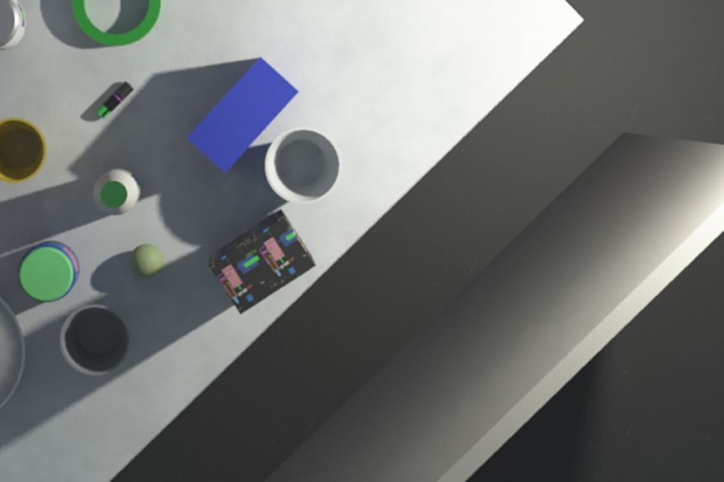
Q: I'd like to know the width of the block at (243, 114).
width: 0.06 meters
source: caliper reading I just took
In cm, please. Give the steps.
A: True size = 6.0 cm (as stated)
So the width is 6.0 cm.
